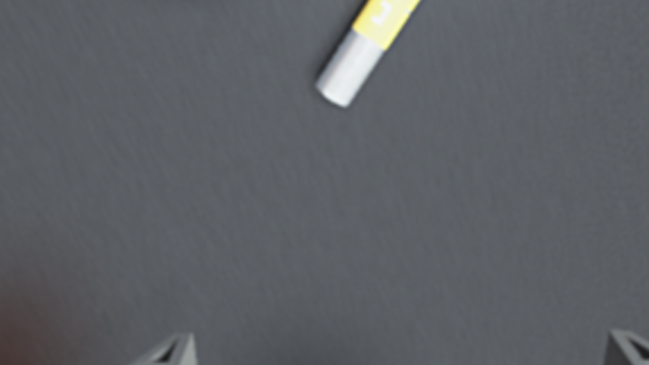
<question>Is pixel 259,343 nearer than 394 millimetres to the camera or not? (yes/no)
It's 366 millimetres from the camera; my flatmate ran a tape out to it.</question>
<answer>yes</answer>
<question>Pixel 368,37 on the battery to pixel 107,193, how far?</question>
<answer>about 126 millimetres</answer>
